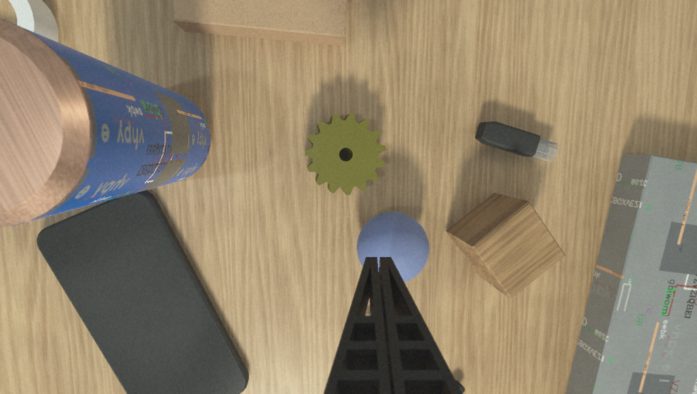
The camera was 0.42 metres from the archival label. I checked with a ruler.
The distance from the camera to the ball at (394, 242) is 0.202 metres.
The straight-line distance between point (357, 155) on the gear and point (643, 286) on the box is 0.208 metres.
